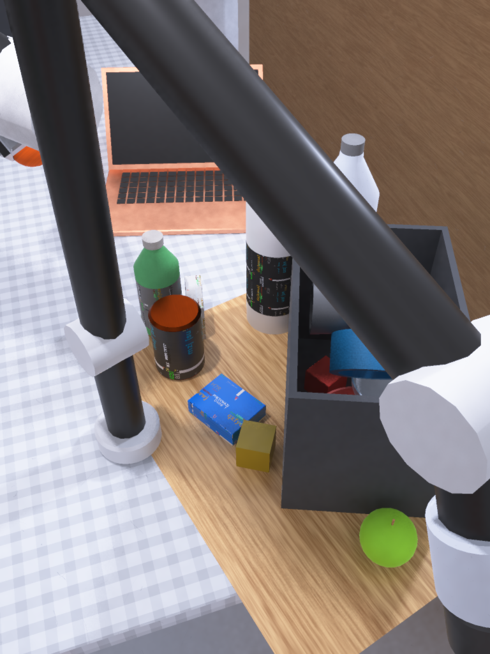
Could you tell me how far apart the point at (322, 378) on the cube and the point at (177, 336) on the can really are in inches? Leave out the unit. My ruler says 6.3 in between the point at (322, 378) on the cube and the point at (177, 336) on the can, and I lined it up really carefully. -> 6.3
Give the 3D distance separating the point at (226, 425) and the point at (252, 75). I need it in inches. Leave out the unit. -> 17.3
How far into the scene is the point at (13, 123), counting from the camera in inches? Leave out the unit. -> 18.4
